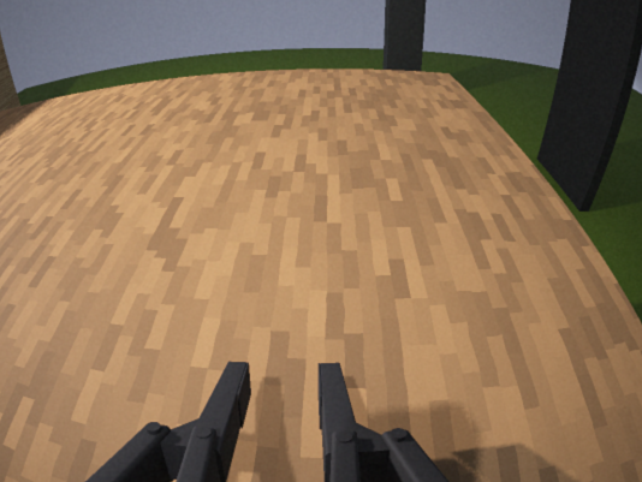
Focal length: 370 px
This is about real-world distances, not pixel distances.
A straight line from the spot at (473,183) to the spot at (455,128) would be 5 inches long.
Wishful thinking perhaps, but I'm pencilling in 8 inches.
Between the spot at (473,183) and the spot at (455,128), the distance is 5 inches.
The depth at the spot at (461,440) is 6 inches.
